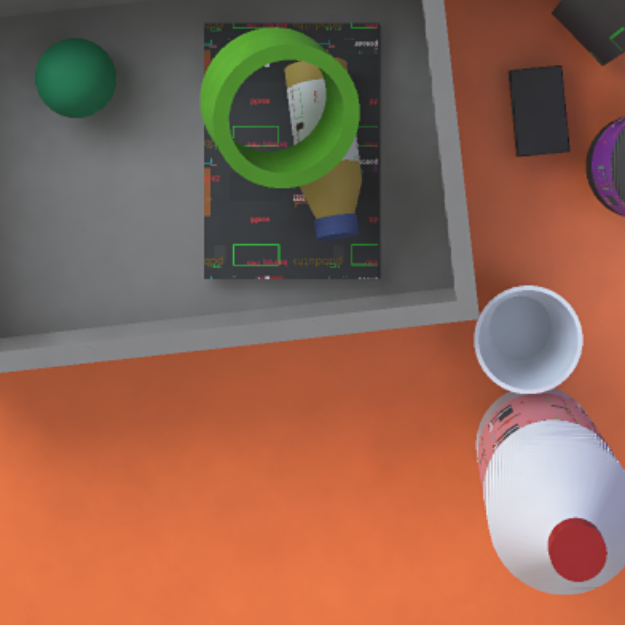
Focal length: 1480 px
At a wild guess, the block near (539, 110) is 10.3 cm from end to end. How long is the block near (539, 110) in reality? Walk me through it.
Distance ~ 106.1 cm
Edges: (534, 67), (543, 153)
Apparent span = sqrt((543 - 534)**2 + (153 - 67)**2) = 86 px
Actual span = distance * apparent span / focal length = 106.1 * 86 / 1480 = 6.2 cm
